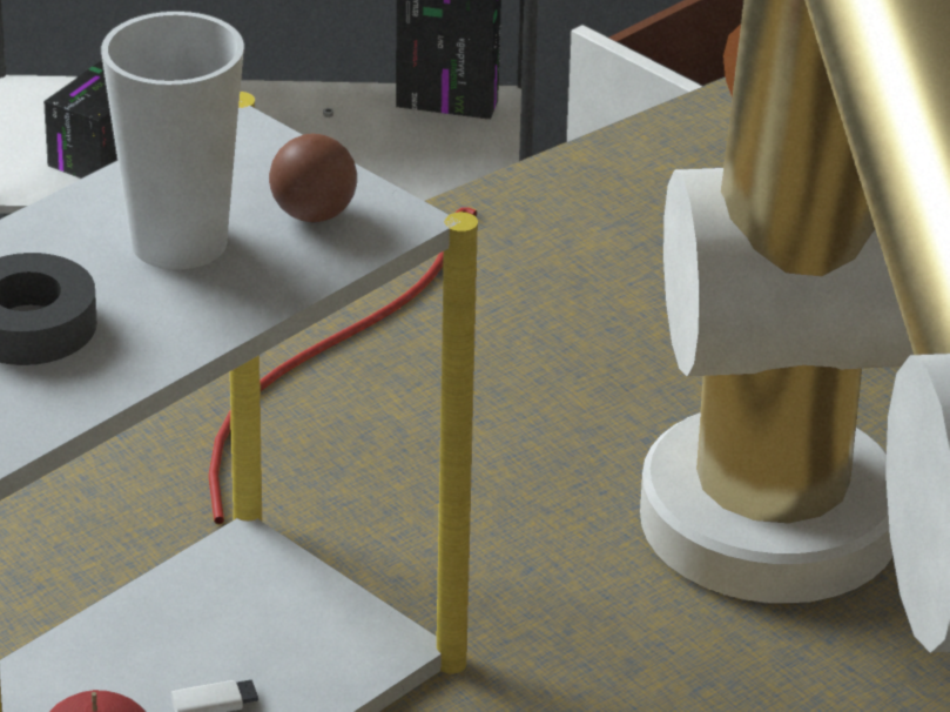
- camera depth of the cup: 5 feet
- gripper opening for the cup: 0.2 feet
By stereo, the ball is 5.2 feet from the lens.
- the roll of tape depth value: 5 feet
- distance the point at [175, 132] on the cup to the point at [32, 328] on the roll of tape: 0.4 feet
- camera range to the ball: 5.2 feet
